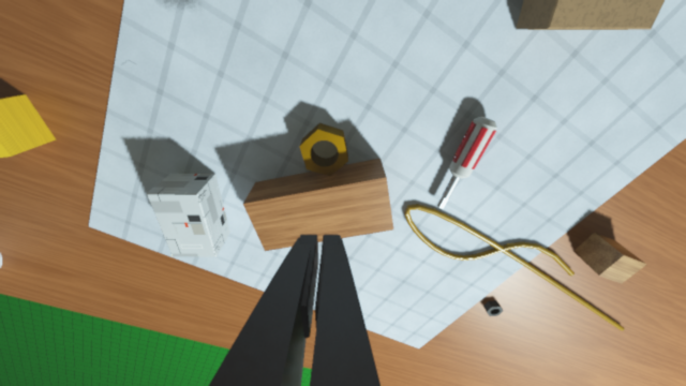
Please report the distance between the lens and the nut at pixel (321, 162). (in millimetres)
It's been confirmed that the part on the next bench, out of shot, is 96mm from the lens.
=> 208mm
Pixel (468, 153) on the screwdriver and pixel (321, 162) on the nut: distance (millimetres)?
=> 109mm
